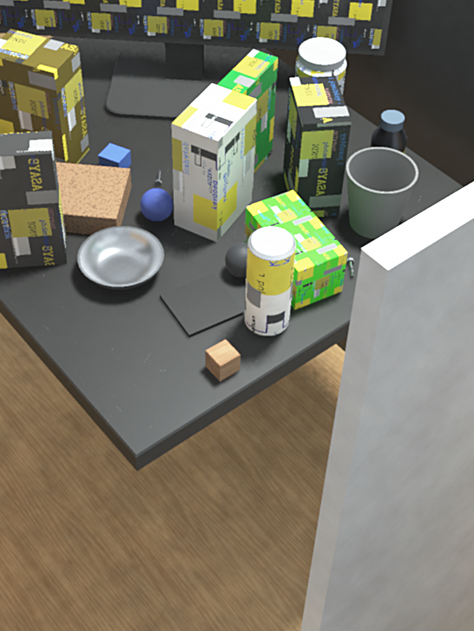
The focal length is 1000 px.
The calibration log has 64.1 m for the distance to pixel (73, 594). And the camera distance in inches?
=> It looks closer to 64.1 inches, so I'd double-check that 64.1 m.
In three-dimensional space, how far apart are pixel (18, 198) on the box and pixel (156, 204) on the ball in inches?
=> ~7.5 inches
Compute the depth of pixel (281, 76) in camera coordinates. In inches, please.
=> ~60.5 inches
